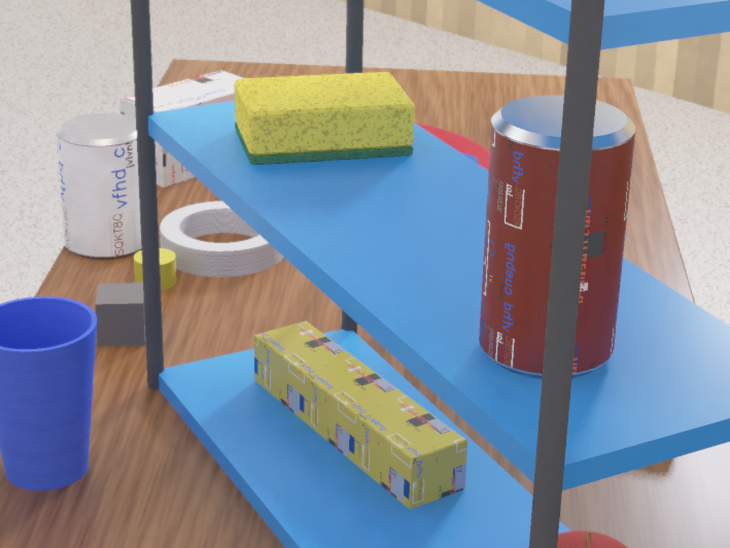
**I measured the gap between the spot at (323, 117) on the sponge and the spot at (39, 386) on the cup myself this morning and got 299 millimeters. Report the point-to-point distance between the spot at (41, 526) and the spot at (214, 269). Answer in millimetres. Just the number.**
461

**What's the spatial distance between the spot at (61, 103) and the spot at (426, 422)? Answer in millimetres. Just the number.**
4254

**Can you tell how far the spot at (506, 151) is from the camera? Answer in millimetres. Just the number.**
856

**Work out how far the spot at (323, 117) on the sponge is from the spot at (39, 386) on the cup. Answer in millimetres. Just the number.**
299

